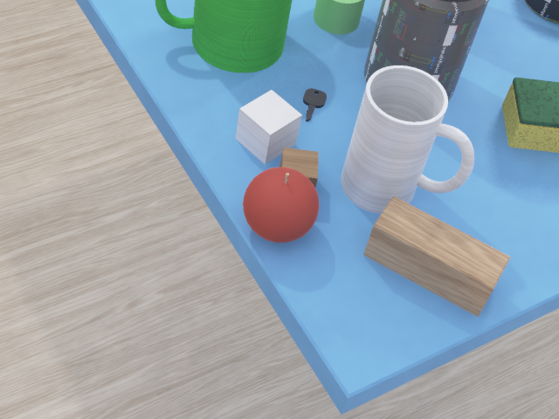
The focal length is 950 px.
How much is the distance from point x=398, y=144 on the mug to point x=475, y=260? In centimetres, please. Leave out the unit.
10.7
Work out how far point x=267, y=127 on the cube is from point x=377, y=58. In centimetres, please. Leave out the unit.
13.6
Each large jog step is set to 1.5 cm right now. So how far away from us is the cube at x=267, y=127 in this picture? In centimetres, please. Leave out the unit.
79.7
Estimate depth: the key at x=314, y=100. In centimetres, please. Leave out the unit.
87.3
